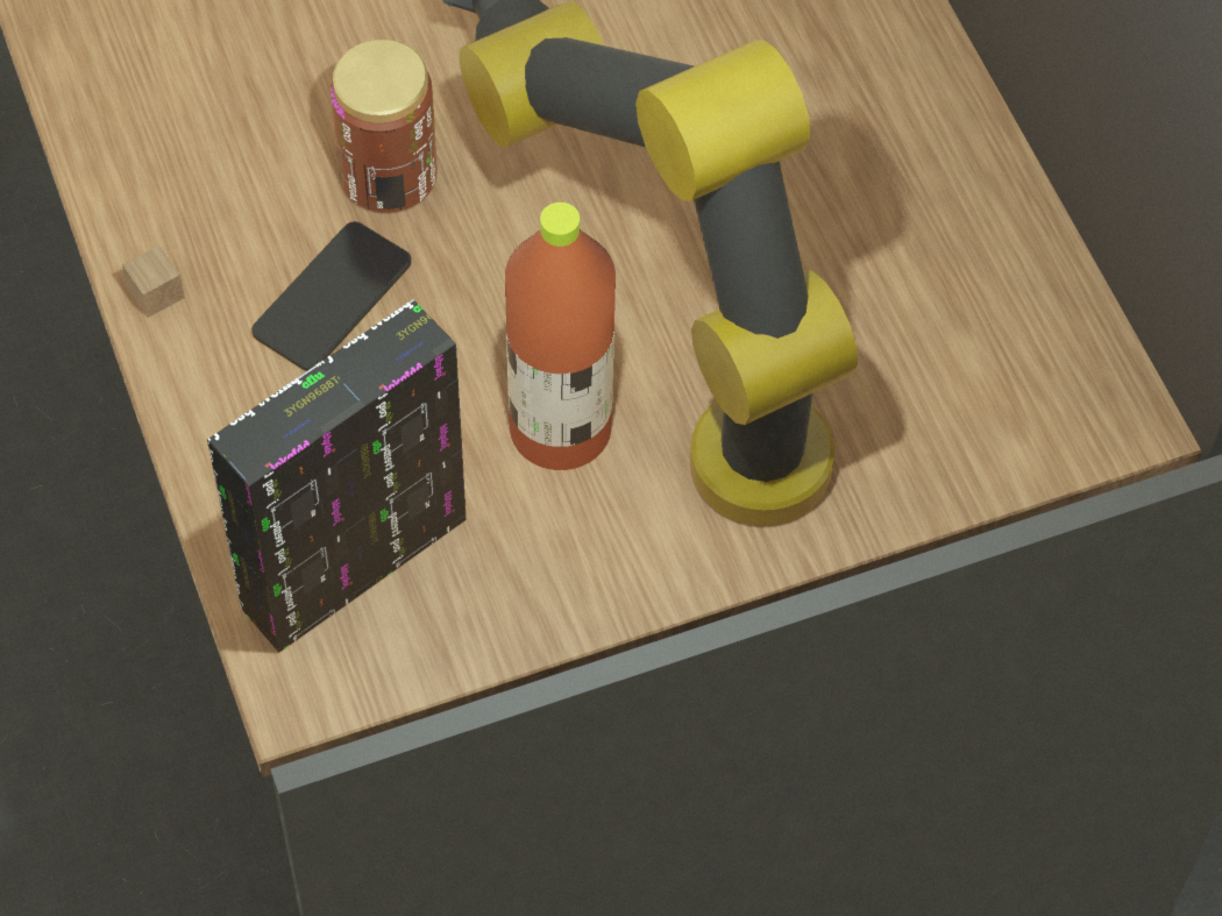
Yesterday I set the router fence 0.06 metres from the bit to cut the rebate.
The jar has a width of 0.09 metres.
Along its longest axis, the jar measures 0.16 metres.
